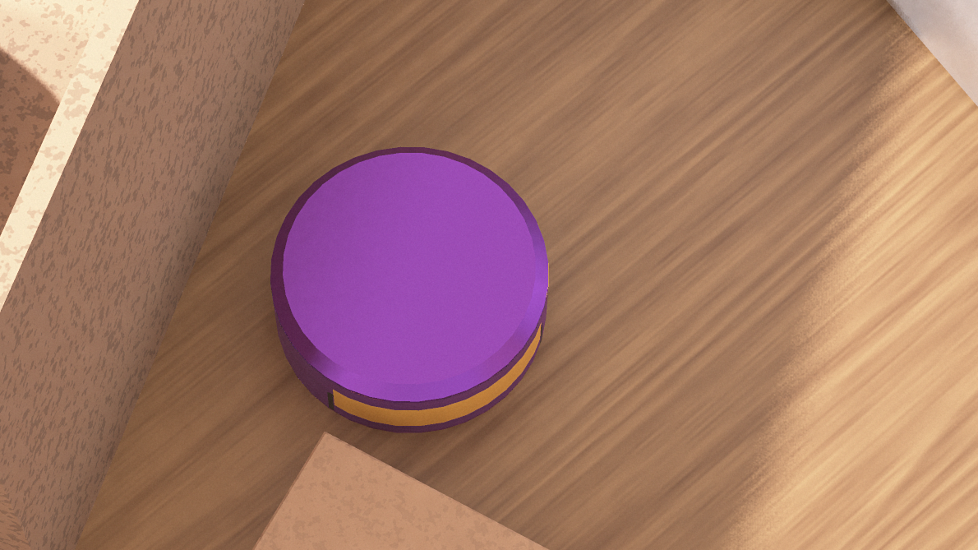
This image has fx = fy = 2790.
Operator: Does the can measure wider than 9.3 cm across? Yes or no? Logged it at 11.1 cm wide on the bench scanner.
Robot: yes
